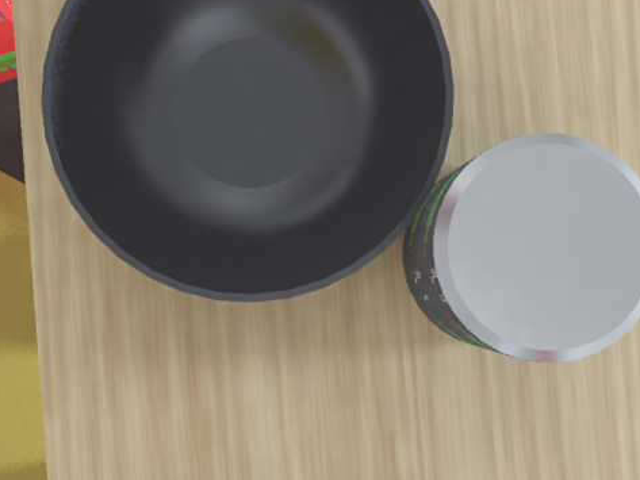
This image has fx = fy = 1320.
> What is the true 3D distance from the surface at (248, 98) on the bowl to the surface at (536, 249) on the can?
They're about 155 mm apart.
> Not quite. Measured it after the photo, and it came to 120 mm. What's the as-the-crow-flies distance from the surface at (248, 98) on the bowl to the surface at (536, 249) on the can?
I'll go with the given 120 mm.
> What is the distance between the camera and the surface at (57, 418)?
Depth: 405 mm.
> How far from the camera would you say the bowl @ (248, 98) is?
407 mm.
